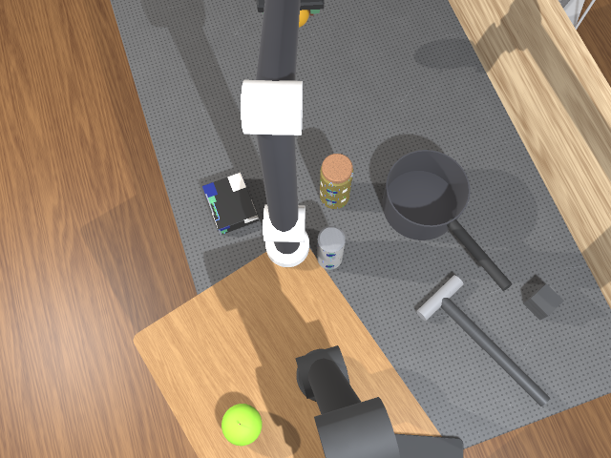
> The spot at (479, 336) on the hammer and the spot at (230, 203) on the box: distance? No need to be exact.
about 58 centimetres
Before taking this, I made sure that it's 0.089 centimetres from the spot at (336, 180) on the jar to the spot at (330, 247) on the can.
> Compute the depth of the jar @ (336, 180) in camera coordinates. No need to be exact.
about 115 centimetres
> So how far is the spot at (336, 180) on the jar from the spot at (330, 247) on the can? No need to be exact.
About 13 centimetres, going by the photo. Is 0.089 centimetres a typo?
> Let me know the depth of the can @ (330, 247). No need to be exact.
about 113 centimetres
